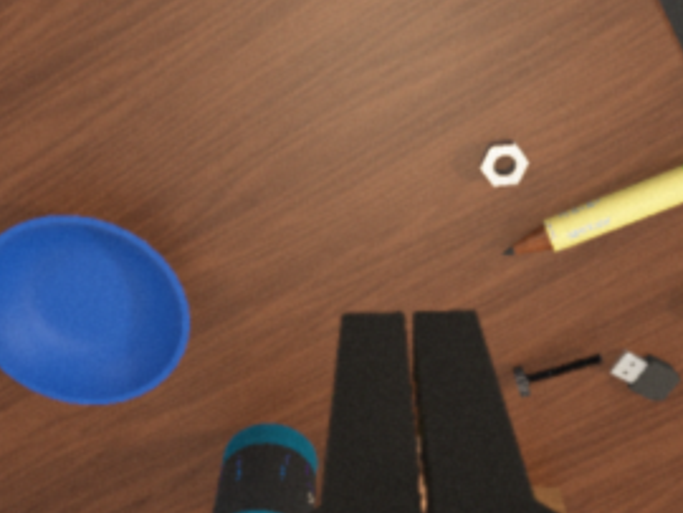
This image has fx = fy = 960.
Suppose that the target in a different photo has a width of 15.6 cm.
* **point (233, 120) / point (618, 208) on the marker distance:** 16 cm.
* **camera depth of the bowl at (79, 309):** 42.5 cm.
